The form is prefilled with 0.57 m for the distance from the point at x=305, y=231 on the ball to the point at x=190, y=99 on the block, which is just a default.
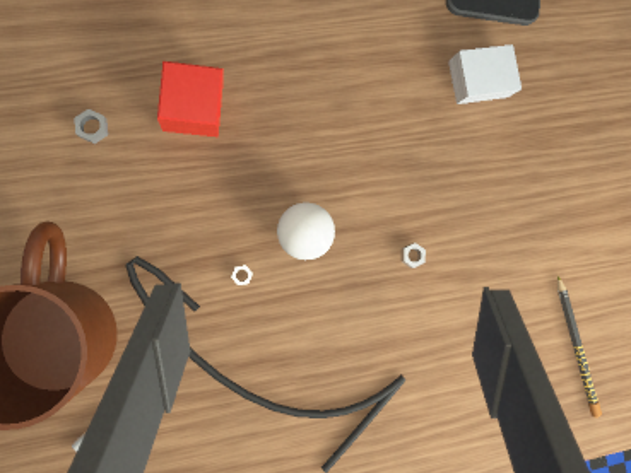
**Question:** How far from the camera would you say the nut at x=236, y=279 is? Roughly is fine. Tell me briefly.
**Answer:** Estimated at 0.4 m.

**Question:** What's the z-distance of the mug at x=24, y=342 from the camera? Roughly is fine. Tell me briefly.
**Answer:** Roughly 0.38 m from the viewpoint.

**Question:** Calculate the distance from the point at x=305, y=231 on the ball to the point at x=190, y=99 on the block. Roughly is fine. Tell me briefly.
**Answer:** Roughly 0.11 m in a straight line.

